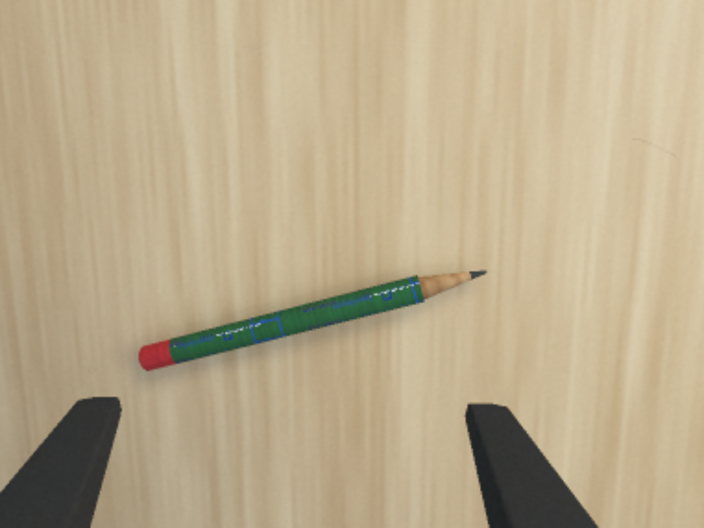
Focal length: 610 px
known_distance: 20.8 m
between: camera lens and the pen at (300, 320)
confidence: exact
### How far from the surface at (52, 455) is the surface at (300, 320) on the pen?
I'd say 10.6 cm.

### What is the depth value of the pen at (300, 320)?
That 20.8 m doesn't fit this picture. I'd estimate 20.8 cm.

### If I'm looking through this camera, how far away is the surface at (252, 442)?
Approximately 23 cm.

